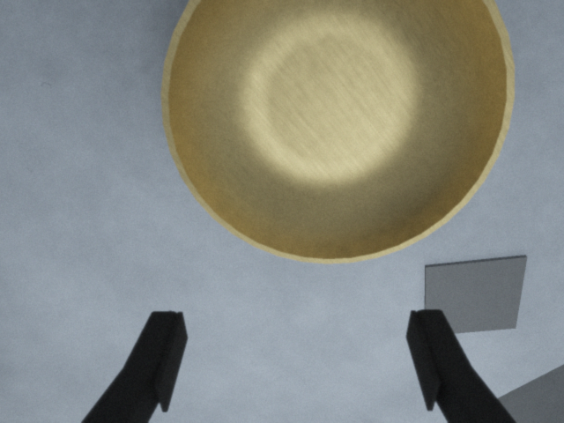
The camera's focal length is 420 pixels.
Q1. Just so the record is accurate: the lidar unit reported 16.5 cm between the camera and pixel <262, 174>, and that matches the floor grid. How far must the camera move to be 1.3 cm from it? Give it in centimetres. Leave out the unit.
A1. 15.2

